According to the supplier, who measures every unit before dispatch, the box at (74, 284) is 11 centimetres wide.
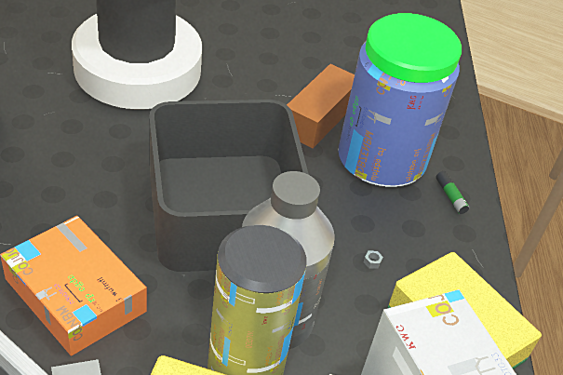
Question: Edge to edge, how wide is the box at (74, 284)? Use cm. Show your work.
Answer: Physical size = 11.0 cm (from the question)
No estimate is needed, so the answer is 11.0 cm.
